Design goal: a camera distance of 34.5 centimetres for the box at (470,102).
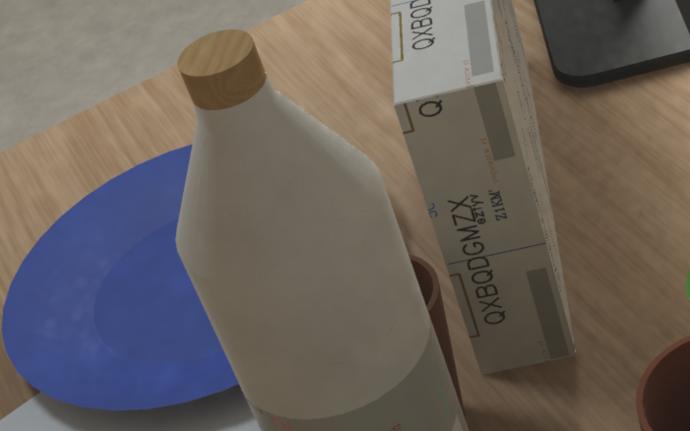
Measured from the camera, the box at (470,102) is 72.7 centimetres away.
